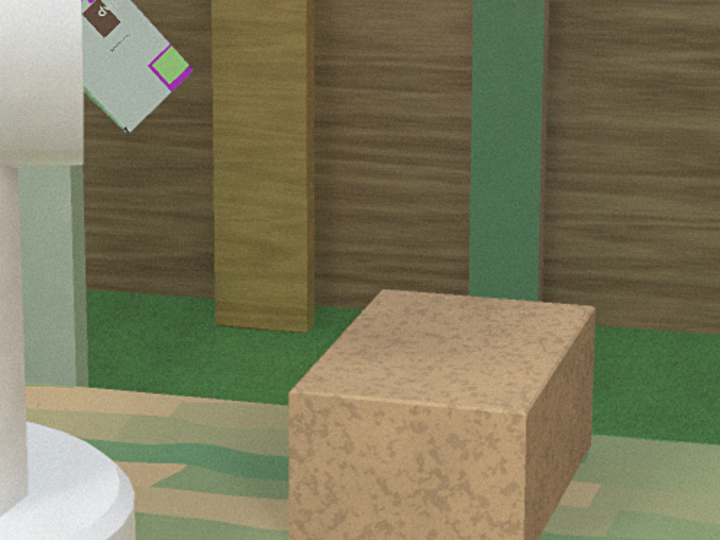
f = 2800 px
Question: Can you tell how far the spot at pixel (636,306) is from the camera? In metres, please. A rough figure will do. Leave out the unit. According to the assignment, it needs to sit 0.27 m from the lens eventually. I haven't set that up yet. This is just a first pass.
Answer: 3.74

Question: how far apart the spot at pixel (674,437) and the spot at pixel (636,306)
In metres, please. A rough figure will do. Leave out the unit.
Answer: 0.43

